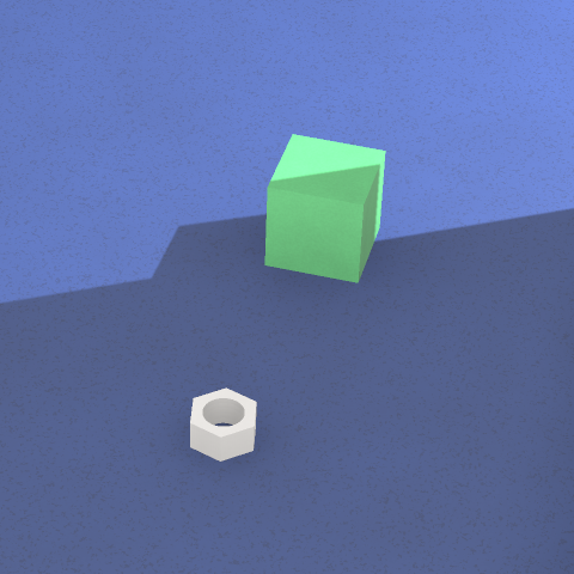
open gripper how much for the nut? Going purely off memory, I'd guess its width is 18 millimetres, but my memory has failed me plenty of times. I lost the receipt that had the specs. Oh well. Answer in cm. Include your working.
Depth: about 60.1 cm
Edges: (190, 423), (255, 426)
Size in the image = sqrt((255 - 190)^2 + (426 - 423)^2) = 65 px
Focal length: about 2010 px
True size = depth * size in the image / focal length = 60.1 * 65 / 2010 = 1.9 cm
